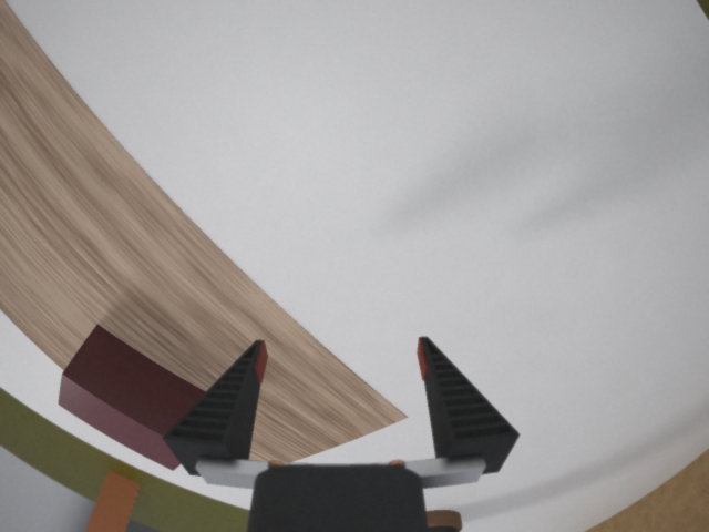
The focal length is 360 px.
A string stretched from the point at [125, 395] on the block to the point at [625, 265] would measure 33 centimeters.
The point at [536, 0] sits 11 centimeters from the camera.
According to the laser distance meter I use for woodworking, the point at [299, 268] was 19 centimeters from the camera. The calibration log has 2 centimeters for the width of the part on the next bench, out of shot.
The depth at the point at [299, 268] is 19 centimeters.
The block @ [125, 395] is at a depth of 20 centimeters.
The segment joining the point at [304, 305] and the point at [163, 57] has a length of 15 centimeters.
